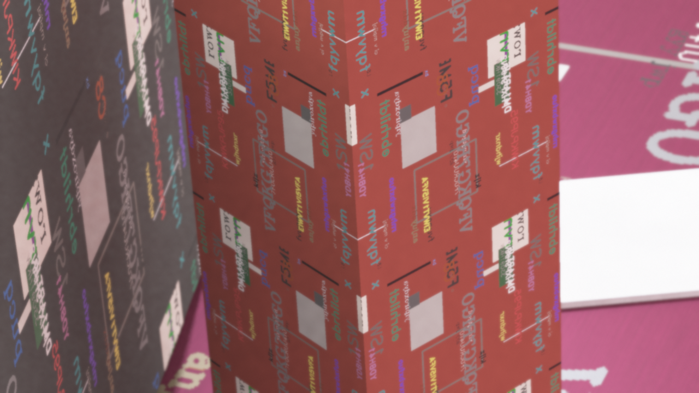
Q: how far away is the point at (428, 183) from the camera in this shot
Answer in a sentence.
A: The z-distance from the camera to the point at (428, 183) is 63.9 centimetres.
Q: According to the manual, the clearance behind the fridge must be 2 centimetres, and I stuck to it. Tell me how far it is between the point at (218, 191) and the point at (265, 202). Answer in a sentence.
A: A string stretched from the point at (218, 191) to the point at (265, 202) would measure 2.1 centimetres.
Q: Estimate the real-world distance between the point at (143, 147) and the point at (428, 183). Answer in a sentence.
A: The distance from the point at (143, 147) to the point at (428, 183) is 14.5 centimetres.
